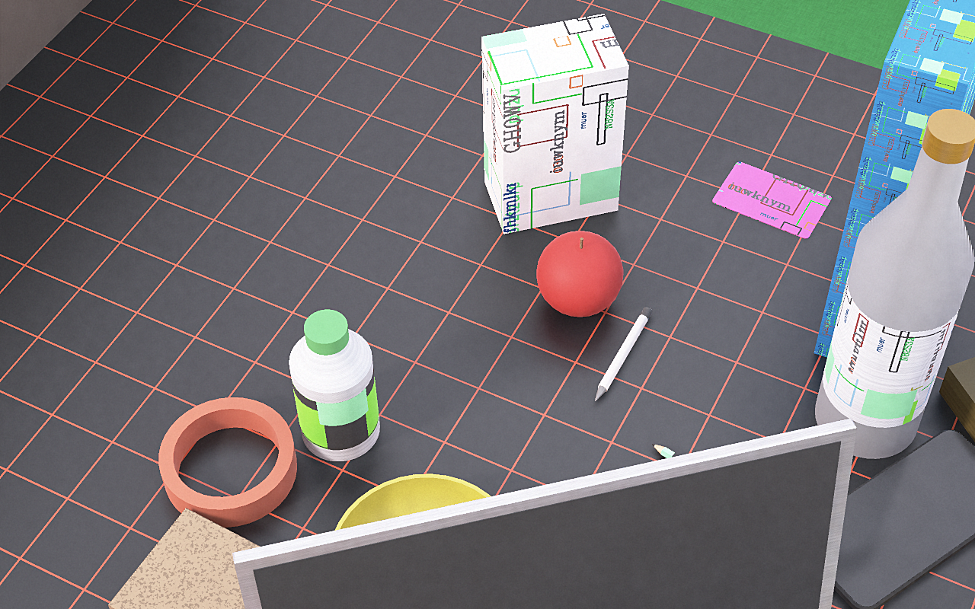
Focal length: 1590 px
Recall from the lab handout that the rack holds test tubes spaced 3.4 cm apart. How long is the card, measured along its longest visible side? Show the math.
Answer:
Distance from the camera ≈ 132.4 cm
Endpoints: (725, 181), (819, 218)
Span in pixels = √((819 − 725)² + (218 − 181)²) = 101 px
True span = distance from the camera × span in pixels ÷ focal length = 132.4 × 101 ÷ 1590 = 8.4 cm
